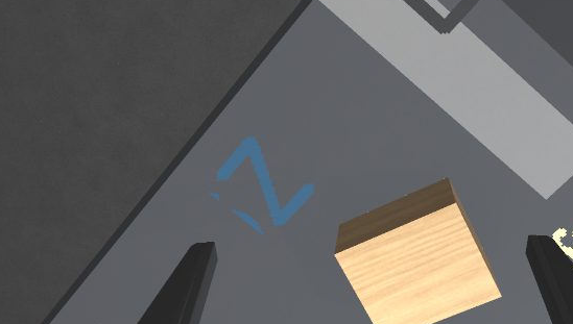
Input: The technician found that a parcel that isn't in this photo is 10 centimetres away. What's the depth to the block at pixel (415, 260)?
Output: 12.9 centimetres.
